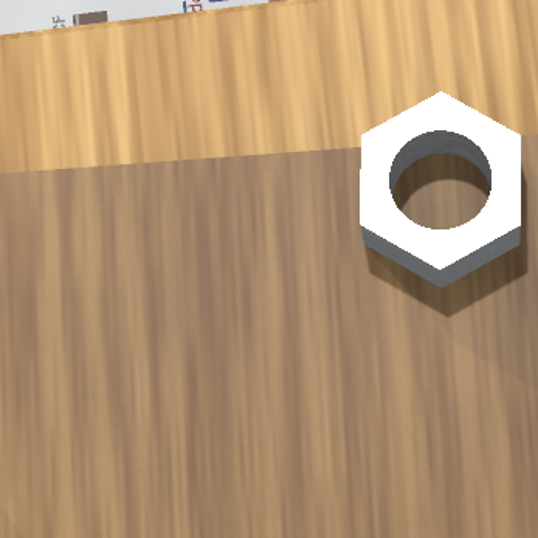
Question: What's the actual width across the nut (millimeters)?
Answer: 32

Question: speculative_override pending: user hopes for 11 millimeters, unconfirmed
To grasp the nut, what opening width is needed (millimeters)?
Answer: 32

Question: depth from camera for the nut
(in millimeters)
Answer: 499

